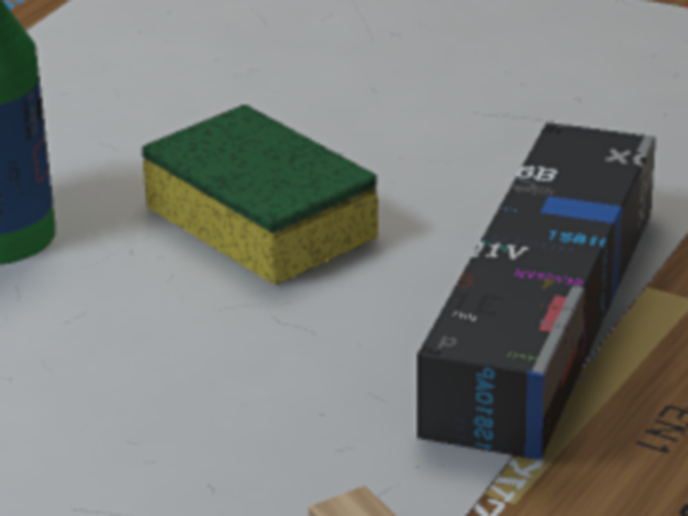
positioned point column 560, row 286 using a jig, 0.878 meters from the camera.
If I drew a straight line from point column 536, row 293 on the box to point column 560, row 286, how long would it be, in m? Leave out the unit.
0.011
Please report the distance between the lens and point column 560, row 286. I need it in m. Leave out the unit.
0.878
